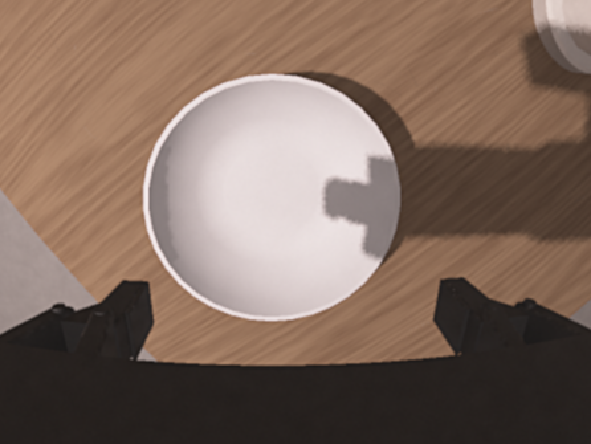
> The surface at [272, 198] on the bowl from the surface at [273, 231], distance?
~24 mm
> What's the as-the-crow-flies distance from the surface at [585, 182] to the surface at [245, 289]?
~294 mm
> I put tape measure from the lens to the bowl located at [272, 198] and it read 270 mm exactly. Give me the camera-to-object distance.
270 mm
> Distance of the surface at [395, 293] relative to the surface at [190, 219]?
~162 mm
